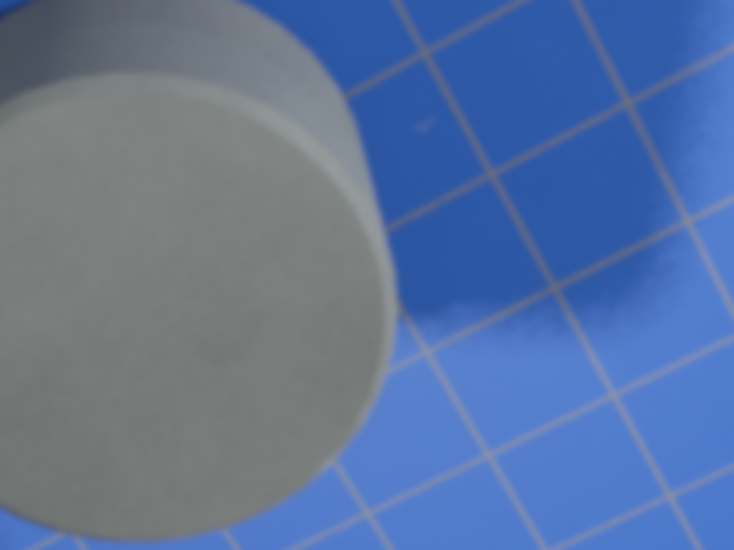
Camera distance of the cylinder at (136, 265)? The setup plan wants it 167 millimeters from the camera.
130 millimeters from the camera.
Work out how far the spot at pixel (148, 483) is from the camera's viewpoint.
That's 138 millimeters.
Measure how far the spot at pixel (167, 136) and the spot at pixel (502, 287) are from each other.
approx 45 millimeters
